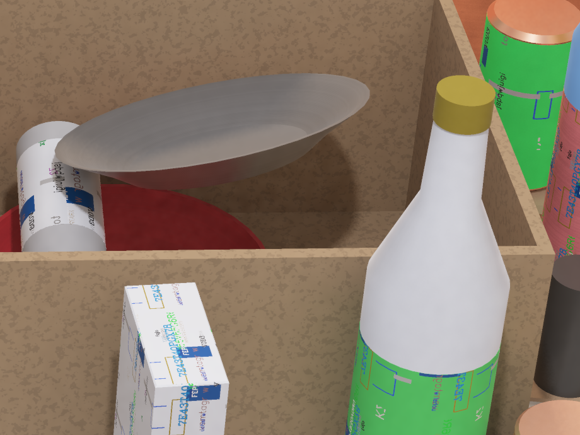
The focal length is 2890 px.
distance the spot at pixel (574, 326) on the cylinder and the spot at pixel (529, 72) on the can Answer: 0.7 feet
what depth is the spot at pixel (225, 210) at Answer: 6.2 feet
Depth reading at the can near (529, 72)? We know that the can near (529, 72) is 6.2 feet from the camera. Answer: 6.2 feet
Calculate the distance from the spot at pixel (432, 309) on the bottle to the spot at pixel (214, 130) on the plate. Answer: 1 foot
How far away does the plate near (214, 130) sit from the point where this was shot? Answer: 5.8 feet
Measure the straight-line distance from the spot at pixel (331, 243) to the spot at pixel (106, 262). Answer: 1.2 feet
